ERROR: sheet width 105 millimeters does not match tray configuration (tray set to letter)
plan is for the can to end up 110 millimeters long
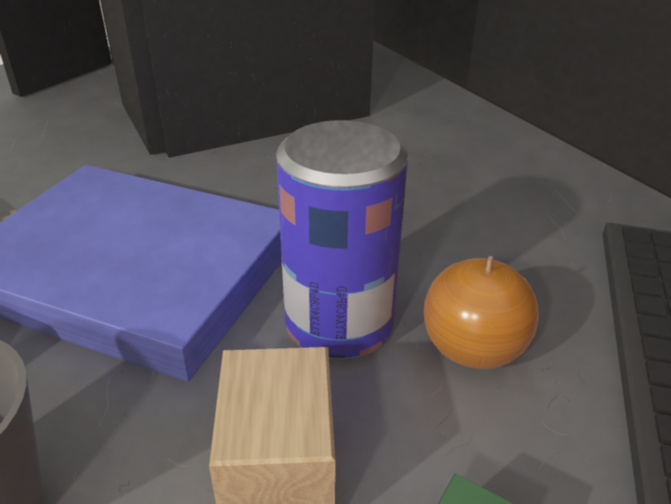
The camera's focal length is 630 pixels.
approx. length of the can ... 132 millimeters
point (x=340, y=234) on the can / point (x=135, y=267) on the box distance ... 150 millimeters
